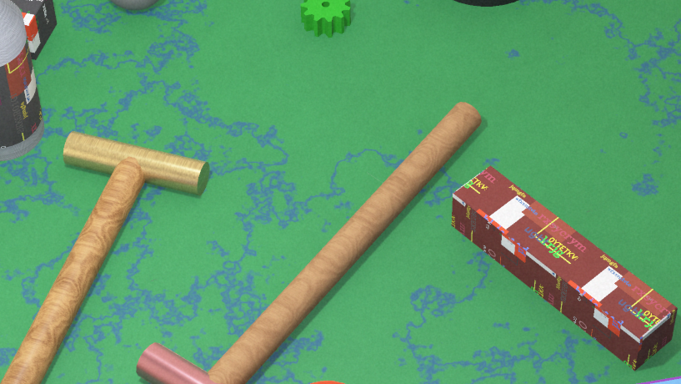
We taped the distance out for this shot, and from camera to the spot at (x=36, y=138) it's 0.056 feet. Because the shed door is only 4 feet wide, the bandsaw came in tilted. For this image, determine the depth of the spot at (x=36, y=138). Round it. About 5 feet, going by the photo. Is 0.056 feet a typo?
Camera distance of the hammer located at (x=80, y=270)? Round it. about 5 feet
